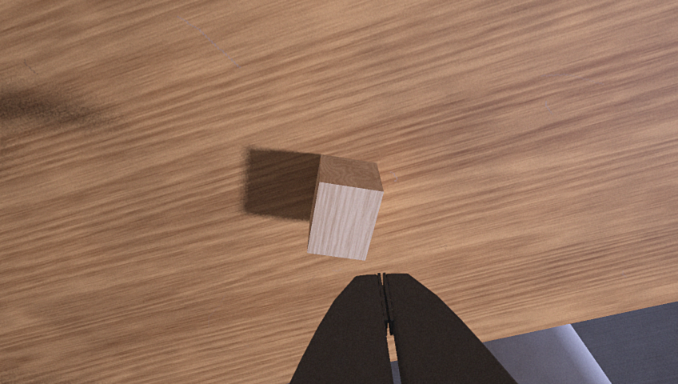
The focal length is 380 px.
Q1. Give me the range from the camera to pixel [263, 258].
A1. about 23.7 centimetres

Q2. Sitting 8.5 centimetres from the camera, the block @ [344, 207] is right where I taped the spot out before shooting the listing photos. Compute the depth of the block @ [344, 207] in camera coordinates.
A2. 8.5 centimetres

